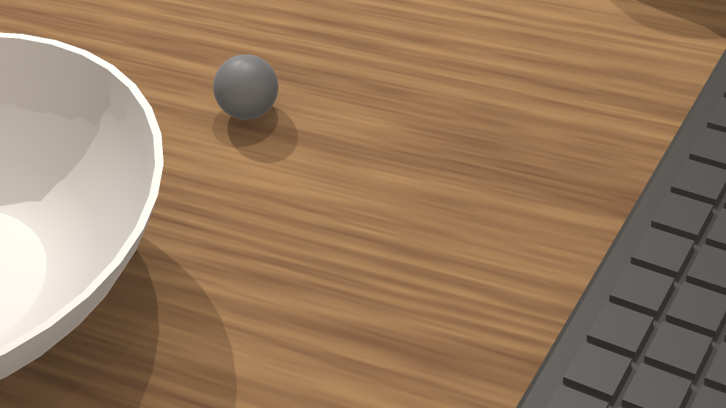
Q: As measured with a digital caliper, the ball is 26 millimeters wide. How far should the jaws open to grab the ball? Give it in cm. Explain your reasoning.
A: Physical size ~ 2.6 cm (as stated)
Answer: 2.6 cm
